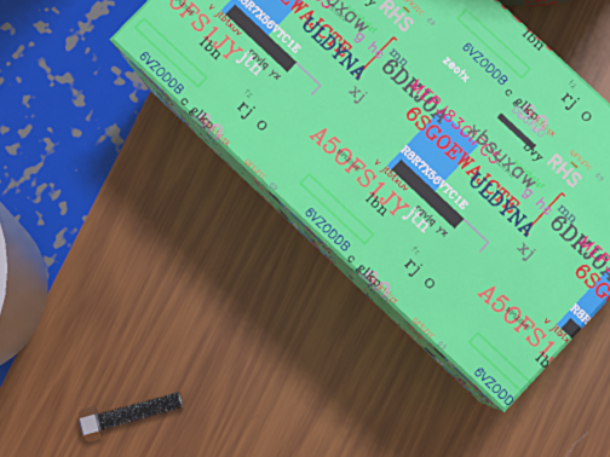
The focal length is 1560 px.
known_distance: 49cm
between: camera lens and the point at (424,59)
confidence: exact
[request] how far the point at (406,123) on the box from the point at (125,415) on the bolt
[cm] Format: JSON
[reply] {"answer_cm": 16.6}
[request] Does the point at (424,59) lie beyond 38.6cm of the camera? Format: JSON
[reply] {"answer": true}
